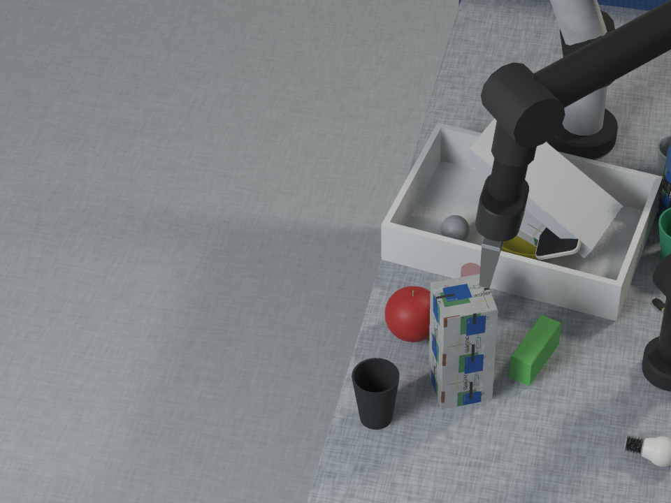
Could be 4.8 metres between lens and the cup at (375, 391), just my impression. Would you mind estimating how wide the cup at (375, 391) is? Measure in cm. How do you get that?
Depth ≈ 220.8 cm
Endpoints: (355, 397), (397, 389)
Size in the image = √((397 − 355)² + (397 − 389)²) = 43 px
Focal length ≈ 1600 px
Physical size = depth × size in the image ÷ focal length = 220.8 × 43 ÷ 1600 = 5.9 cm
